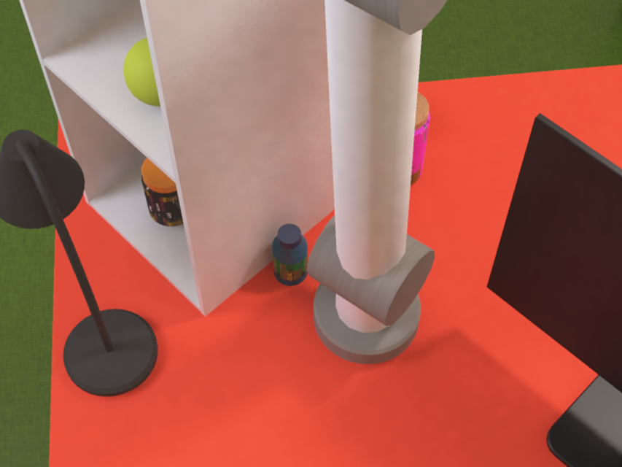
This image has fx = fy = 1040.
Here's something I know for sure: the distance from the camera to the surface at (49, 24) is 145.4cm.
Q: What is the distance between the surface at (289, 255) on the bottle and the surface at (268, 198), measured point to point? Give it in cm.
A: 11cm.
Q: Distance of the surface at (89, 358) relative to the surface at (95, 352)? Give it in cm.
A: 1.3cm.
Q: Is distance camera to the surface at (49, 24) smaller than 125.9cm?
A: No.
